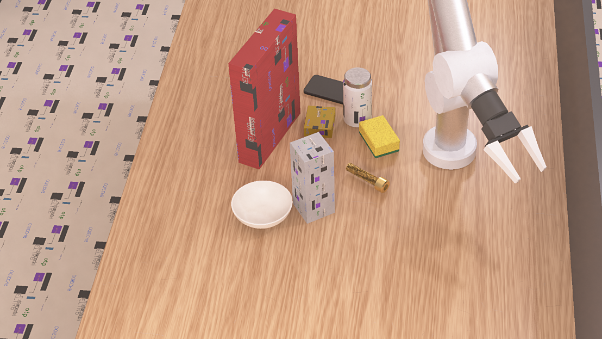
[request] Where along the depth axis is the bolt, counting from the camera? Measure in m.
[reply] 2.38
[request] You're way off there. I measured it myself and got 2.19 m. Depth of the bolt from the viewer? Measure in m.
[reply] 2.19
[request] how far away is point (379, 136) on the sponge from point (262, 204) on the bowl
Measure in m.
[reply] 0.29
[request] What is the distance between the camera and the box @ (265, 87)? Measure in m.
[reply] 2.14
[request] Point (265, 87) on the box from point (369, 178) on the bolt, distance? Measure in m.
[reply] 0.27
